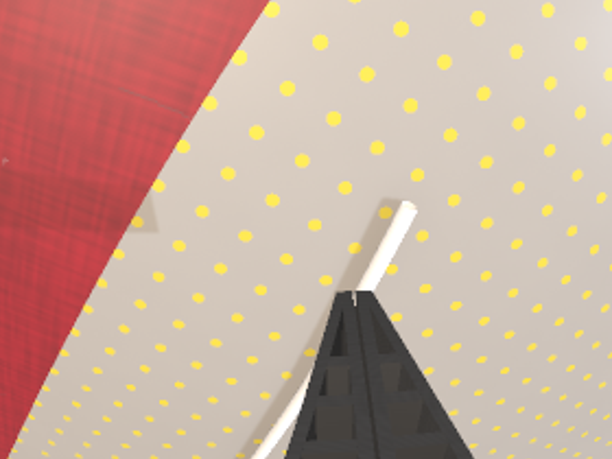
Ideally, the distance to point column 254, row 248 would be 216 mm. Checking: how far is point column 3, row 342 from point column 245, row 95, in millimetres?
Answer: 158 mm
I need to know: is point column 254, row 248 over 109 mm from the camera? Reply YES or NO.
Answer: YES
